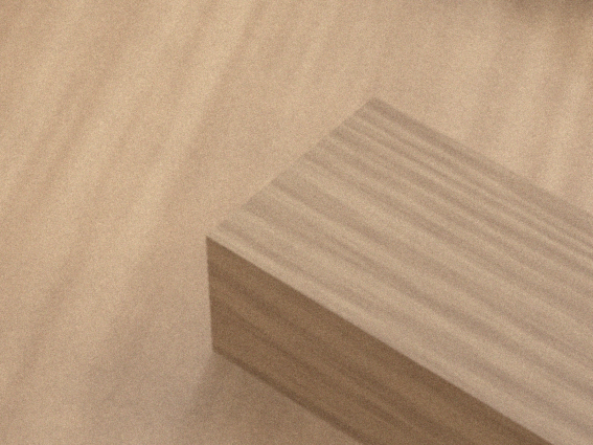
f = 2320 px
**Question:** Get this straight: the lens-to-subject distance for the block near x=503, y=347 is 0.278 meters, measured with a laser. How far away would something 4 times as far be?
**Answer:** 1.112 meters

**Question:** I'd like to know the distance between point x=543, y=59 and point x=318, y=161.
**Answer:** 0.06 meters

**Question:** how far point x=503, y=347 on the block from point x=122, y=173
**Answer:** 0.076 meters

